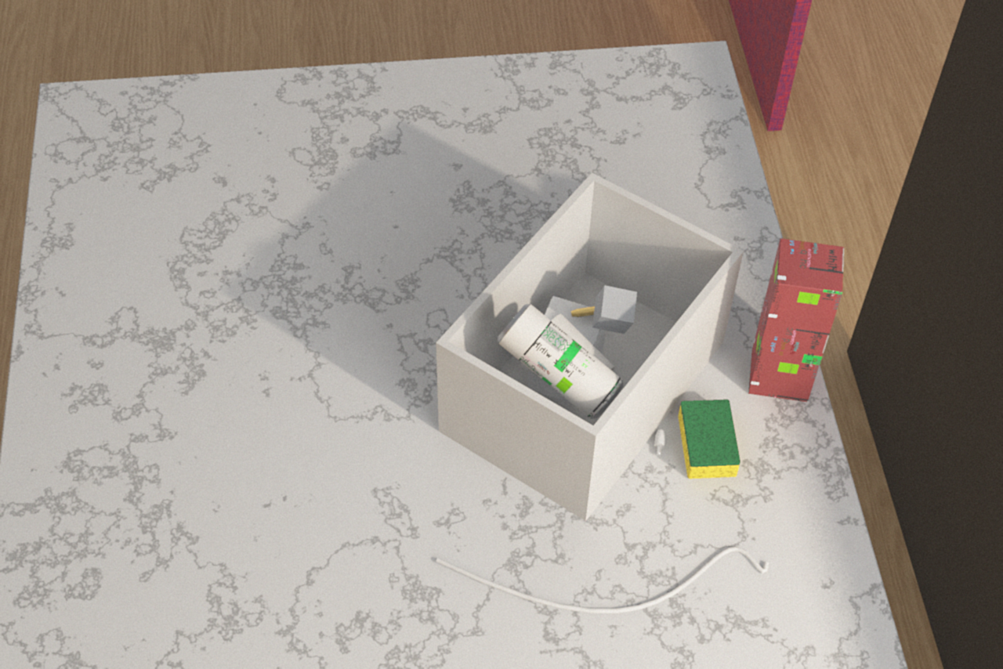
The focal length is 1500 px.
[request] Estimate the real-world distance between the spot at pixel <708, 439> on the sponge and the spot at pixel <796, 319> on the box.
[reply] Approx. 0.17 metres
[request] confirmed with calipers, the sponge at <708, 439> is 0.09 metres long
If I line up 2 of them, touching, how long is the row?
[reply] 0.18 metres
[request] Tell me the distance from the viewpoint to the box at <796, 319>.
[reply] Approx. 1.62 metres
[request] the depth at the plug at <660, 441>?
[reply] Approx. 1.69 metres
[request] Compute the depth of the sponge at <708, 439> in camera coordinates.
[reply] Approx. 1.67 metres
